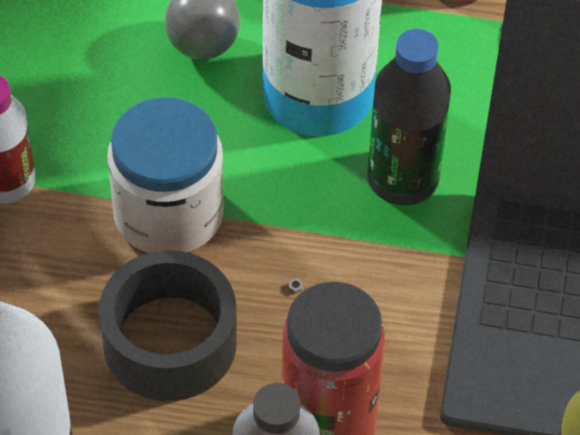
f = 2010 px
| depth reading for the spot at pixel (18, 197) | 1.527 meters. |
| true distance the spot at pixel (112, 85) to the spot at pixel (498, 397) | 0.406 meters. |
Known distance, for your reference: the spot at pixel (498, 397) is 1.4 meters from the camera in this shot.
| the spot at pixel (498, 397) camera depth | 1.4 meters. |
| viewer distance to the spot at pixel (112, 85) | 1.563 meters. |
